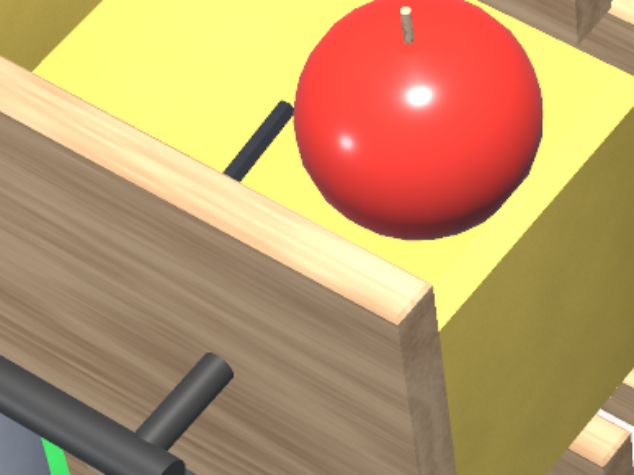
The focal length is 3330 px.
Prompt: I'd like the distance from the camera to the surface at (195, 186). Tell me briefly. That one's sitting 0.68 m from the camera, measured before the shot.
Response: Depth: 0.68 m.

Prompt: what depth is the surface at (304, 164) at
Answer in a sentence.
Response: It's 0.788 m away.

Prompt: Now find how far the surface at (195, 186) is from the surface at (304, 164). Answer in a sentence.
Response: I get 0.11 m.

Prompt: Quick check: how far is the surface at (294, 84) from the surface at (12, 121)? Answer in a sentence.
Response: I get 0.151 m.

